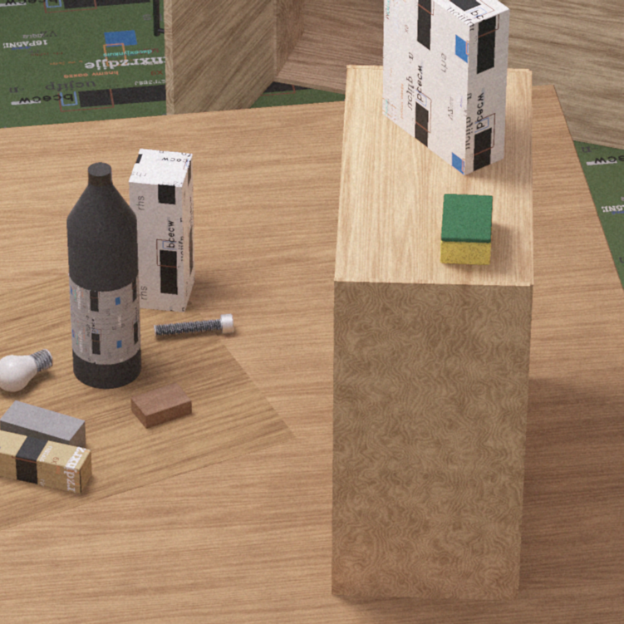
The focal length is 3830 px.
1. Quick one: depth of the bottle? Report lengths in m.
Roughly 4.76 m from the viewpoint.
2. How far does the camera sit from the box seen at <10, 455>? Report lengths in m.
4.71 m.
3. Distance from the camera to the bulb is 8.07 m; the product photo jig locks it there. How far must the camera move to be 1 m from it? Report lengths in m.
It works out to 7.07 m.
